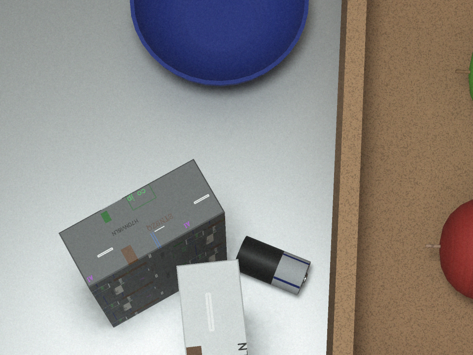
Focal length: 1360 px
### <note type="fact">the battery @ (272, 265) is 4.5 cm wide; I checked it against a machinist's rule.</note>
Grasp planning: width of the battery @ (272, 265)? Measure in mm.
45 mm

